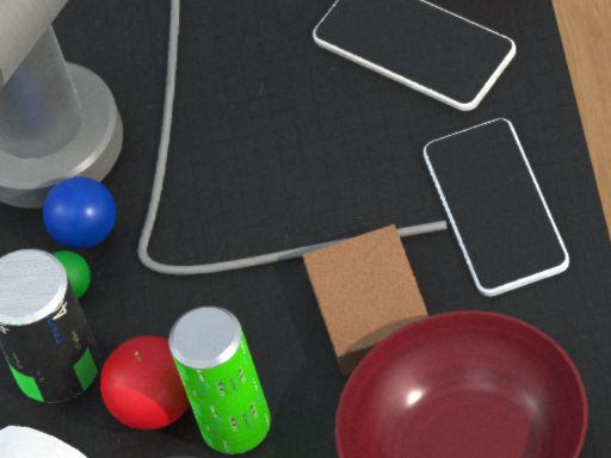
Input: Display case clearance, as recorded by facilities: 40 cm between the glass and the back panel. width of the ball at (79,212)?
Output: About 6 cm across.
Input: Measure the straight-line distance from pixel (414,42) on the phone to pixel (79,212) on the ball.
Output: ~31 cm
